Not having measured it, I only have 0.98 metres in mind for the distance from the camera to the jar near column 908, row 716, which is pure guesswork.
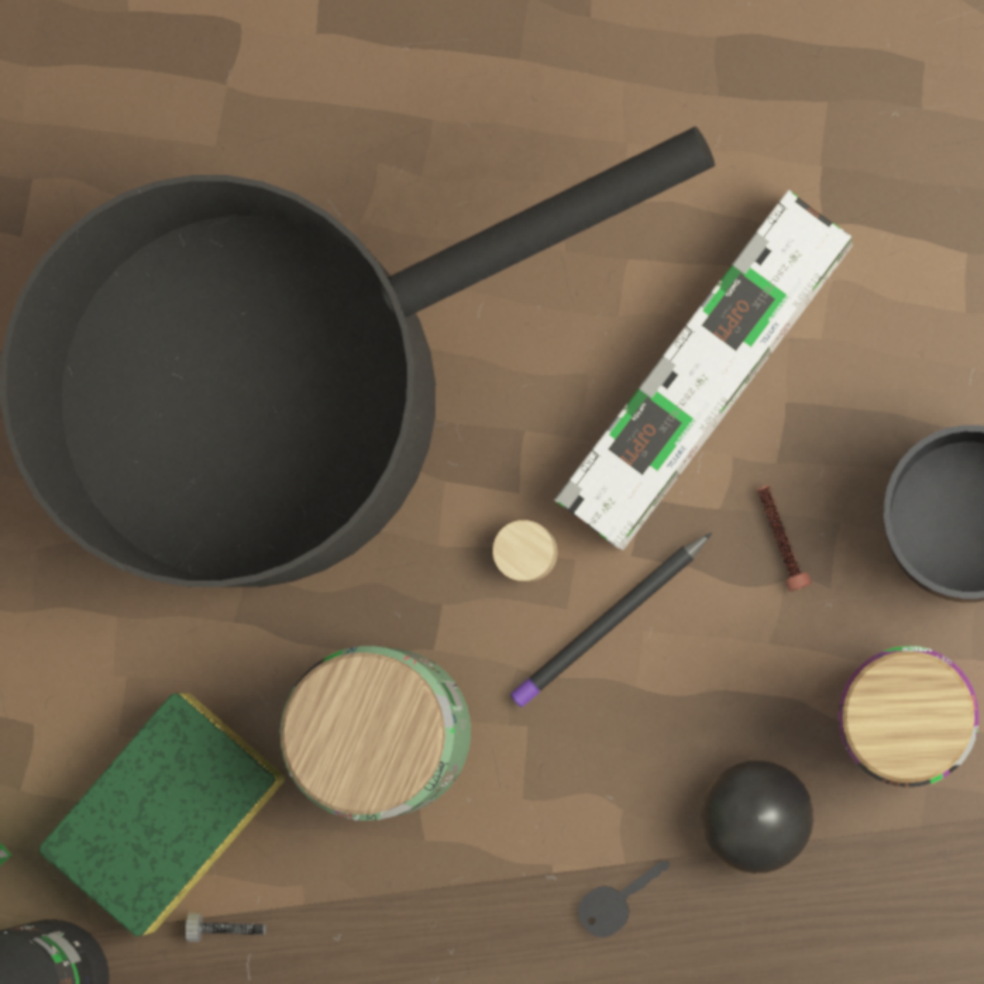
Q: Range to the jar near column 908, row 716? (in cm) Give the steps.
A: True span: about 6.6 cm
Endpoints: (859, 667), (957, 766)
Span in the image = sqrt((957 - 859)^2 + (766 - 667)^2) = 139 px
Focal length: about 3930 px
Depth = focal length * true span / span in the image = 3930 * 6.6 / 139 = 186.6 cm
